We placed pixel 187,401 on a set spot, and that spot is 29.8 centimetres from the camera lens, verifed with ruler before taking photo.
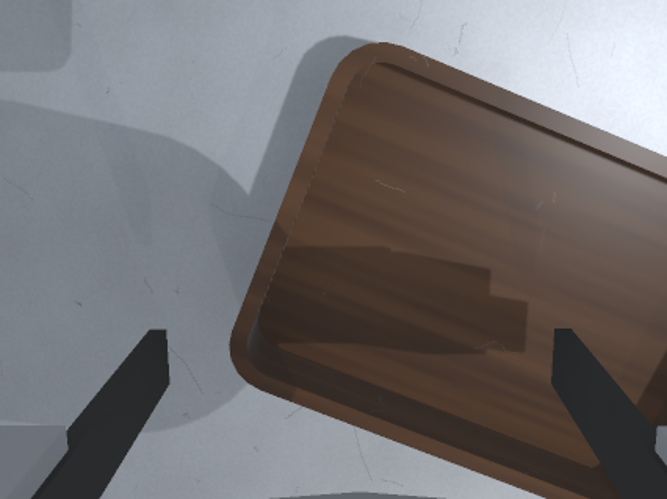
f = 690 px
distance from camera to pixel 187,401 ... 29.8 centimetres.
